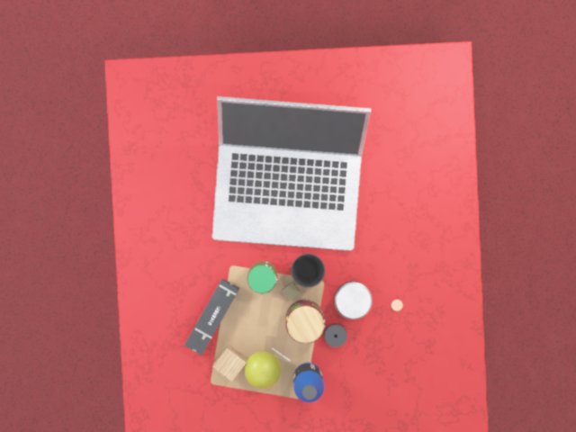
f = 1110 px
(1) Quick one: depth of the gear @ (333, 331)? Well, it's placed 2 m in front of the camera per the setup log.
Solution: 2 m.
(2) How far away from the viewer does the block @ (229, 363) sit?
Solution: 1.98 m.
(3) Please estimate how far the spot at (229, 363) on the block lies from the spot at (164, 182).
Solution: 0.35 m.
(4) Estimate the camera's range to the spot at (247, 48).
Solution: 2.54 m.
